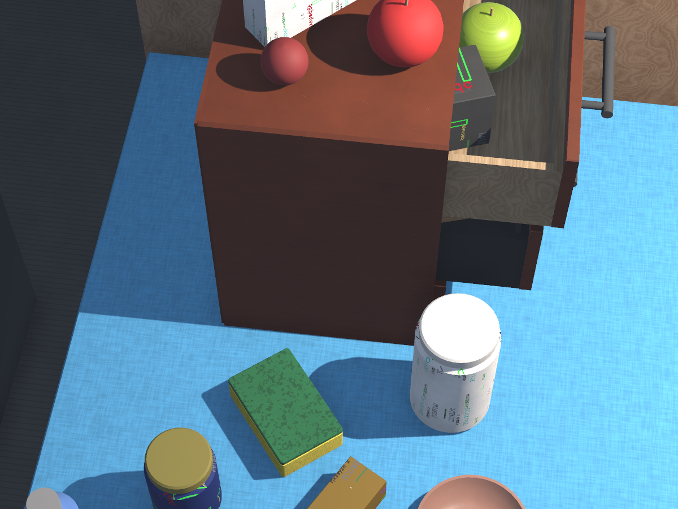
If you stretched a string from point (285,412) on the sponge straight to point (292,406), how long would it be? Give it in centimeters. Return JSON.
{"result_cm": 1}

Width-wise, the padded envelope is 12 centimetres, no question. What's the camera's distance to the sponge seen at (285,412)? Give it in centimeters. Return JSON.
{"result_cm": 146}

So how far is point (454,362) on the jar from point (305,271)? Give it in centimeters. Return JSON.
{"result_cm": 19}

